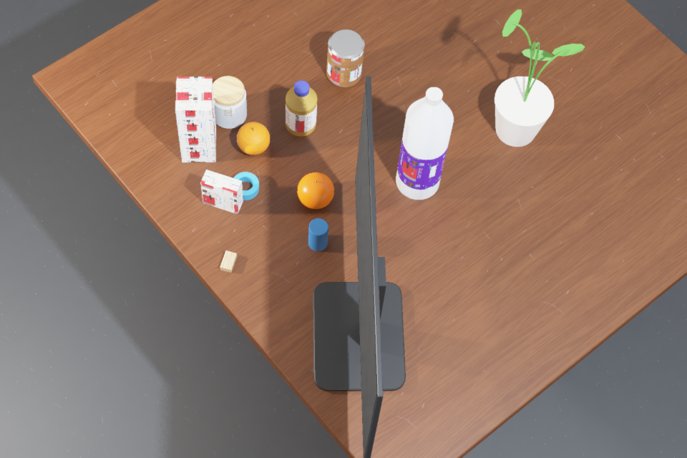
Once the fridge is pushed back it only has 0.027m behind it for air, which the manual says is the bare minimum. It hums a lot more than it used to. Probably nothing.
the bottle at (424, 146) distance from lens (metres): 2.4
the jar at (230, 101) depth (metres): 2.5
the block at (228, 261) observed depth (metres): 2.4
